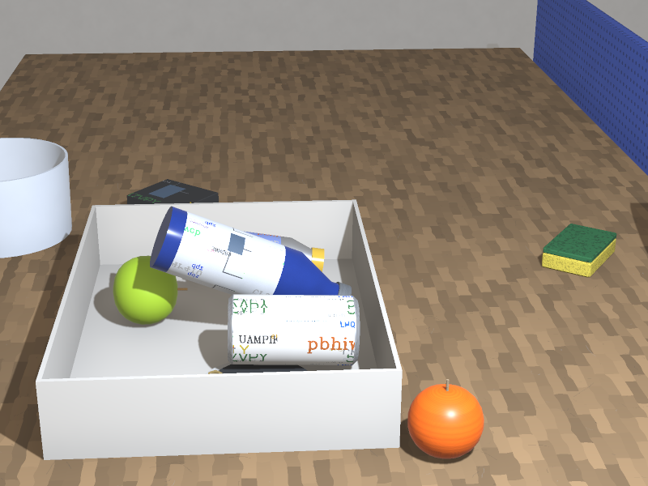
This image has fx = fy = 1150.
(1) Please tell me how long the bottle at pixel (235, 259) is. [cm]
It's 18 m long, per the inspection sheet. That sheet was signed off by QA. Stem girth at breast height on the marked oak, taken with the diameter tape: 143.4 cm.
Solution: That 18 m doesn't fit this picture. I'd estimate 18 cm.
